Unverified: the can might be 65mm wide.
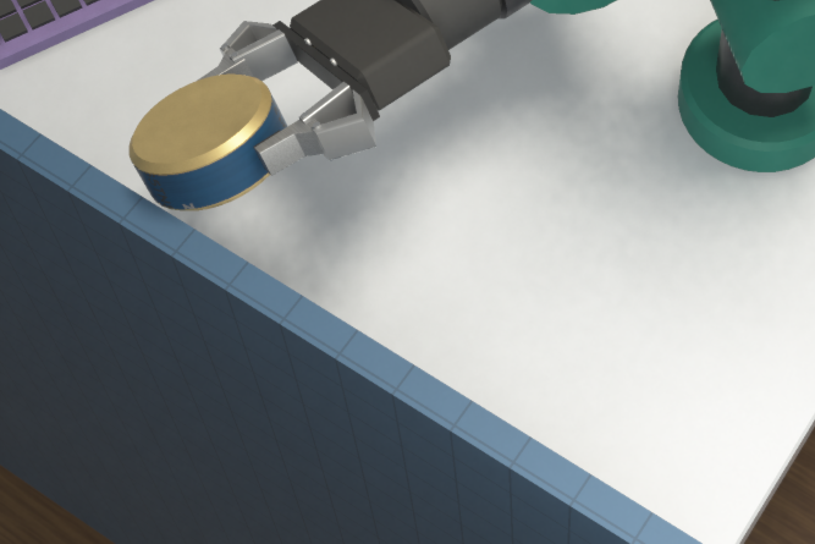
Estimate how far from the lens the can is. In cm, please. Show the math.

Physical size ≈ 8.2 cm
Opposite edges: (140, 177), (277, 108)
Size in pixels = √((277 − 140)² + (177 − 108)²) = 153 px
Focal length ≈ 1820 px
Depth = focal length × physical size / size in pixels = 1820 × 8.2 / 153 = 97.5 cm
